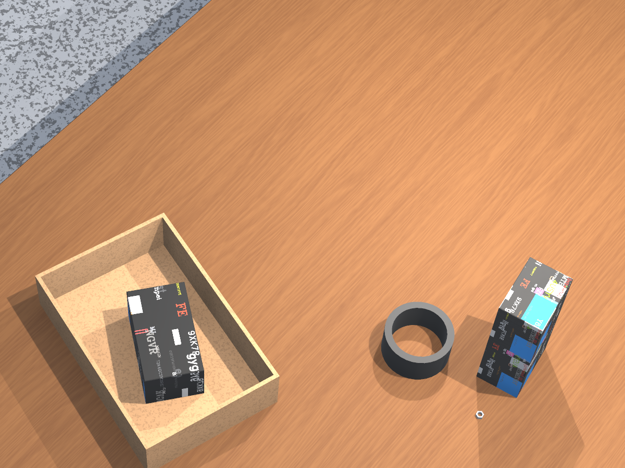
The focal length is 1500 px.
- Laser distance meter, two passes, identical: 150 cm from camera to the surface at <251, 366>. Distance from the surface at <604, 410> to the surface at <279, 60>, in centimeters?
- 55 cm
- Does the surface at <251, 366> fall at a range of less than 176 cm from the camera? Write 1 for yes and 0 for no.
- 1
